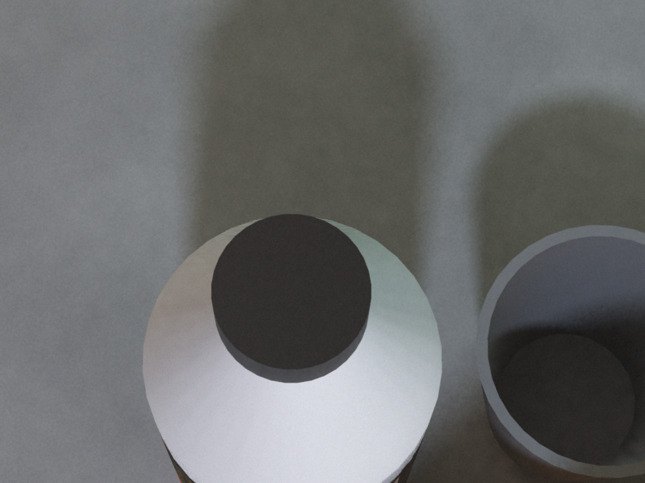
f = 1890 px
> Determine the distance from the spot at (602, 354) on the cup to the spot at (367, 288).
Approximately 21.9 cm.
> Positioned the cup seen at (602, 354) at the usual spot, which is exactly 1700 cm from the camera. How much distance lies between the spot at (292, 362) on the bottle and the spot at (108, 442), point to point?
Approximately 21.5 cm.
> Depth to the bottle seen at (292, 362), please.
Approximately 34.9 cm.
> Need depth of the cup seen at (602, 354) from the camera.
It looks closer to 55.8 cm, so I'd double-check that 1700 cm.
